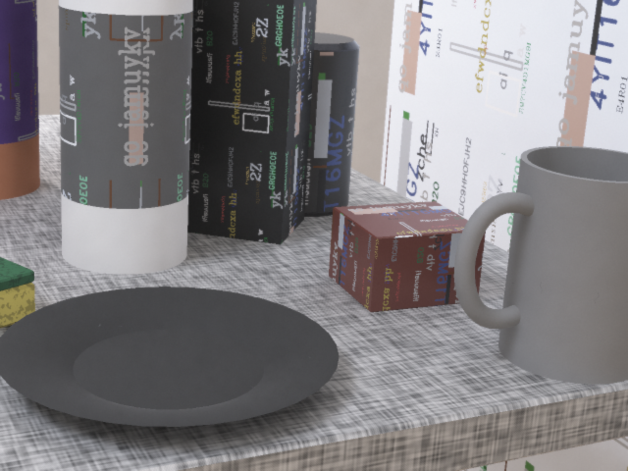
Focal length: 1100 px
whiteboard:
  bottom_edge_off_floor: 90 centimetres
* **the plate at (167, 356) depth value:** 52.5 centimetres.
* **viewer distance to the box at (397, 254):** 60 centimetres.
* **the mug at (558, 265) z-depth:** 52 centimetres.
